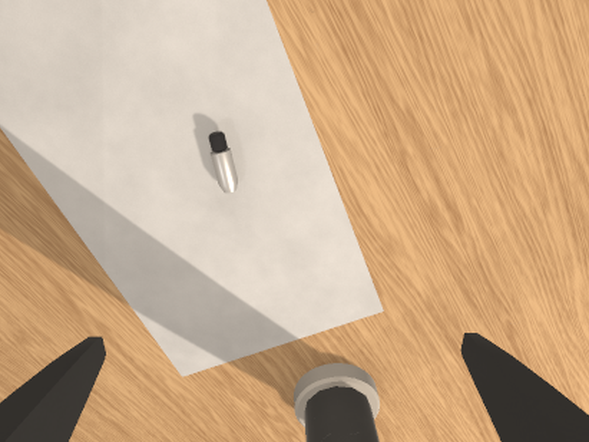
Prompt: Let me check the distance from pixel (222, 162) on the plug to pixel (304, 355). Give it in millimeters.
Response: 221 millimeters

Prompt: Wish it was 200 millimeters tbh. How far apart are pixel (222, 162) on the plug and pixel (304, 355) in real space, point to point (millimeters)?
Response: 221 millimeters

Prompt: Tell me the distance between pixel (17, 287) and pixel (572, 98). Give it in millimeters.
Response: 492 millimeters

